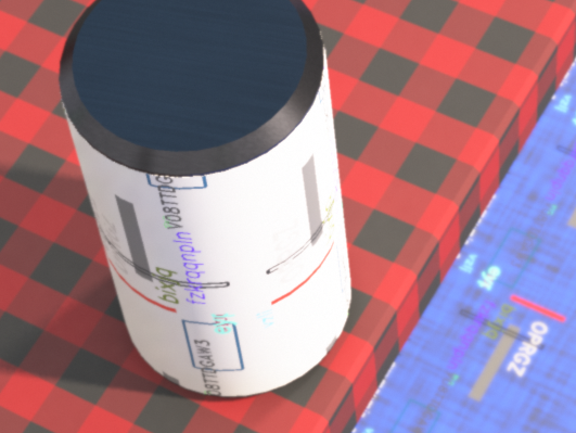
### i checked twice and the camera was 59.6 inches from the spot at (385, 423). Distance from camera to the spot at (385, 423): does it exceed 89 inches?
no

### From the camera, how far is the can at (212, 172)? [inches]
20.6 inches

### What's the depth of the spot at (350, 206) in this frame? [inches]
25.9 inches

